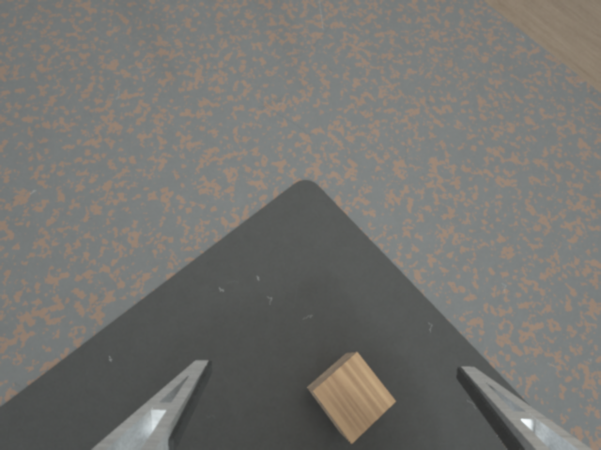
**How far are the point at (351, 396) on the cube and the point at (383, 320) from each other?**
5.9 cm

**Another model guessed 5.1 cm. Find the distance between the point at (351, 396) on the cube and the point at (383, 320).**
5.9 cm

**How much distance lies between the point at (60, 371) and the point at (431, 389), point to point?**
21.7 cm

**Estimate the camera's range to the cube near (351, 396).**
19.4 cm

